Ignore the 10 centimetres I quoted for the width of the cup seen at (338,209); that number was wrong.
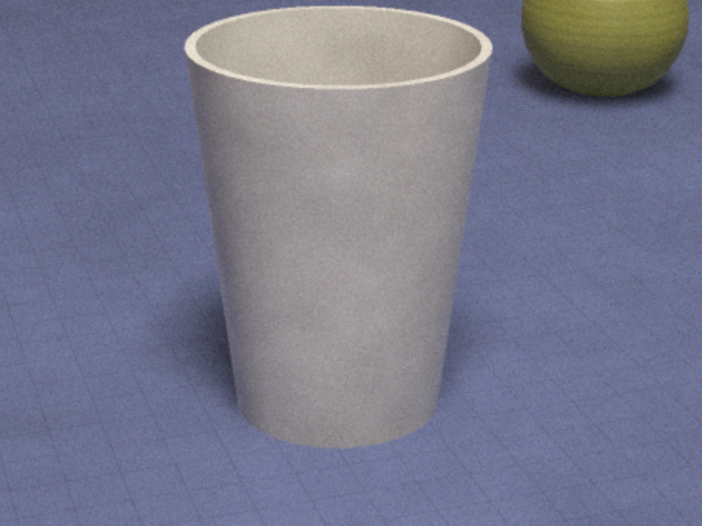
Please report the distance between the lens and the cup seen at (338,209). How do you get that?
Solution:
True size ≈ 7.2 cm
Endpoints: (212, 227), (463, 227)
Size in the image = 463 − 212 = 251 px
Focal length ≈ 1710 px
Depth = focal length × true size ÷ size in the image = 1710 × 7.2 ÷ 251 = 49.1 cm
